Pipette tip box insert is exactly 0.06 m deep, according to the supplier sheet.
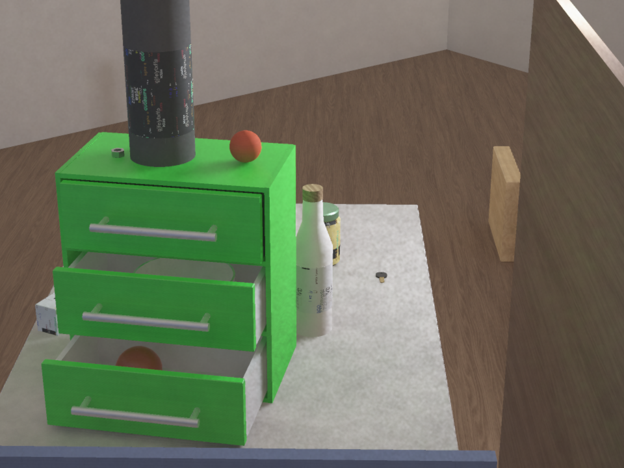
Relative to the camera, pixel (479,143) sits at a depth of 5 m.
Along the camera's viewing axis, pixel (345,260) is 2.05 m out.
